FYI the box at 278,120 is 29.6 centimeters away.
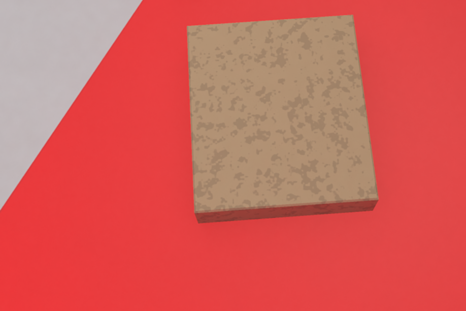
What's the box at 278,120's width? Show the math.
Distance from the camera ≈ 29.6 cm (as stated)
Edges: (191, 124), (366, 112)
Size in the image = √((366 - 191)² + (124 - 112)²) = 175 px
Focal length ≈ 680 px
Physical size = distance from the camera · size in the image / focal length = 29.6 · 175 / 680 = 7.6 cm
